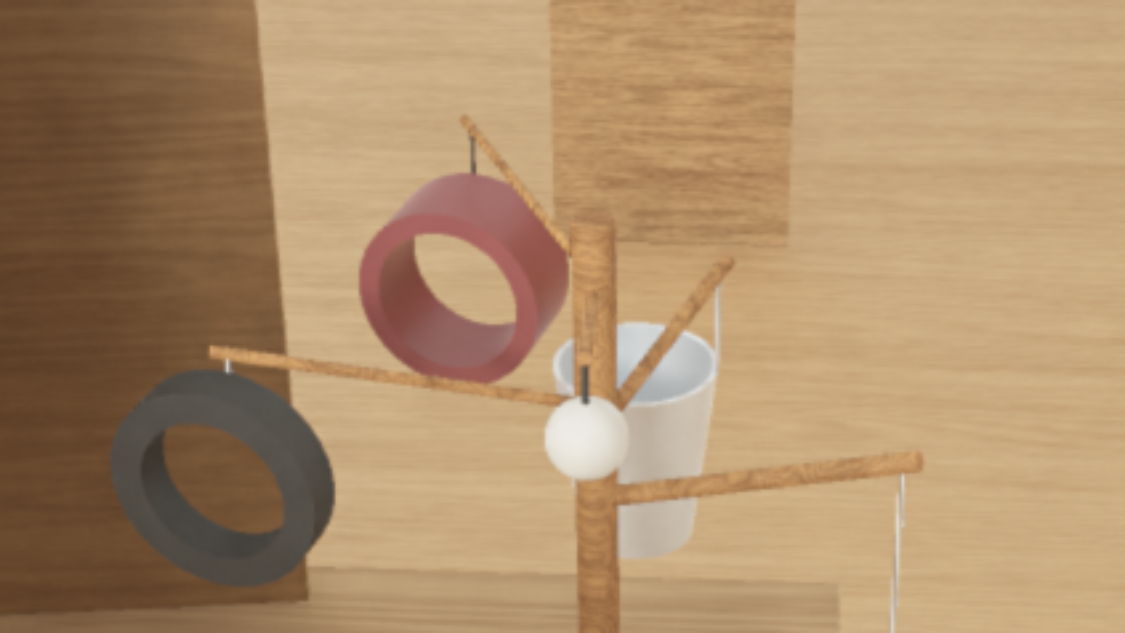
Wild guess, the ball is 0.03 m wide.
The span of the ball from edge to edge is 0.04 m.
